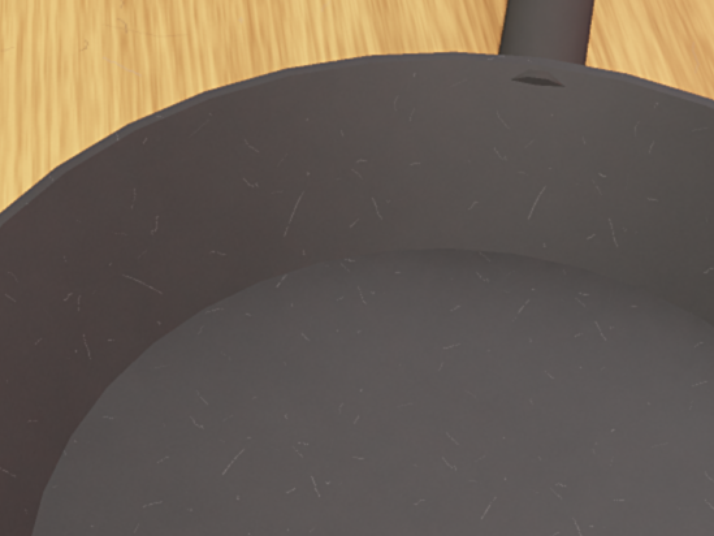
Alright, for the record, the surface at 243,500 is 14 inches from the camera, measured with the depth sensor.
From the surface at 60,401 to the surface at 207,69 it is 5 inches.
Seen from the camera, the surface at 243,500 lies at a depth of 14 inches.
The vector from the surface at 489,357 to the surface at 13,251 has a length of 4 inches.
